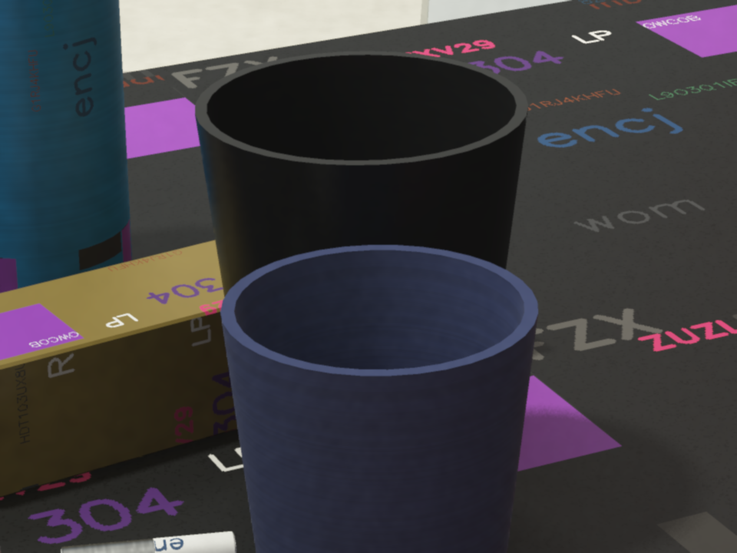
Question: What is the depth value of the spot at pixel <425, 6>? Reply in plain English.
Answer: The range from the camera to the spot at pixel <425, 6> is 2664 mm.

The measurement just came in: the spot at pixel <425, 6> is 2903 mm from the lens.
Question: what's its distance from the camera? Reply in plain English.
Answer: Relative to the camera, the spot at pixel <425, 6> sits at a depth of 2903 mm.

